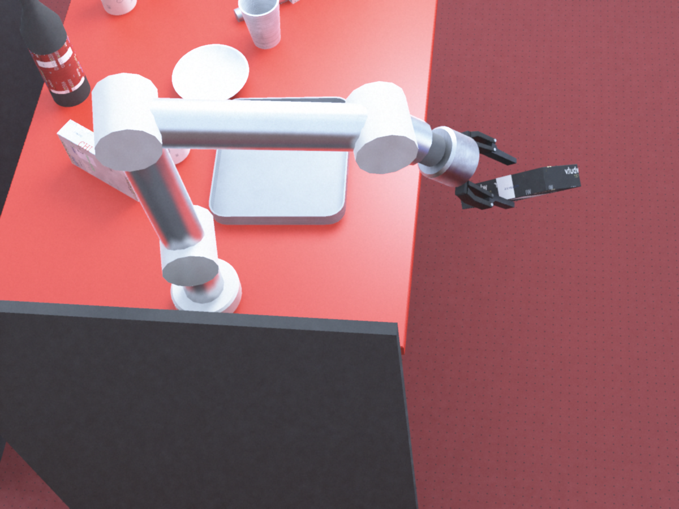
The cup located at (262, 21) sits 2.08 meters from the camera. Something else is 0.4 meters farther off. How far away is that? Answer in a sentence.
Going by the figure you gave, it's 2.48 meters.

